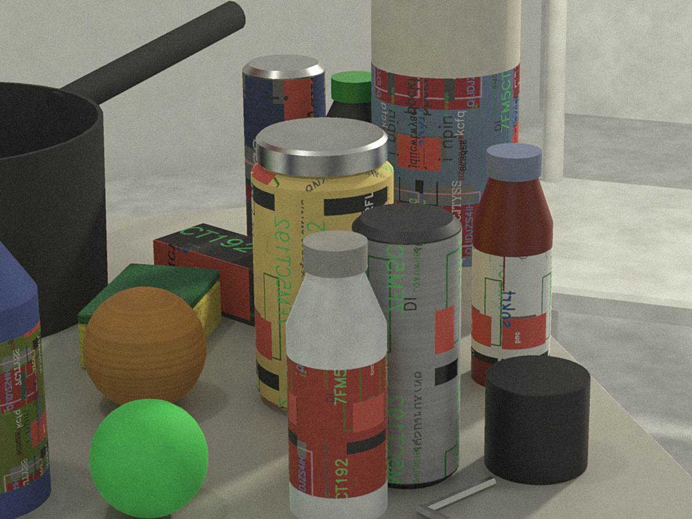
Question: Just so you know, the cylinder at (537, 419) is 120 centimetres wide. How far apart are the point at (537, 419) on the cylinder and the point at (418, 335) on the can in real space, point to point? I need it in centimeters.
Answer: 7.5 centimetres or so.

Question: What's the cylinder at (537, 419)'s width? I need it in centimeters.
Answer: I think there's been a mix-up: it looks like 5.2 centimetres, not 120 centimetres.

